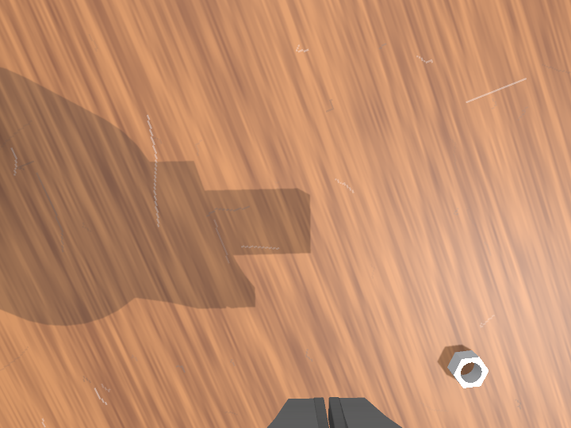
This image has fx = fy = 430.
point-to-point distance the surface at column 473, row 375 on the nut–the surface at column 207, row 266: 4 in.
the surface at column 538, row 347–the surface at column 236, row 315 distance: 4 in.
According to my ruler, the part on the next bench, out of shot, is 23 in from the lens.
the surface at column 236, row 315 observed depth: 5 in.
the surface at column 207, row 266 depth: 5 in.
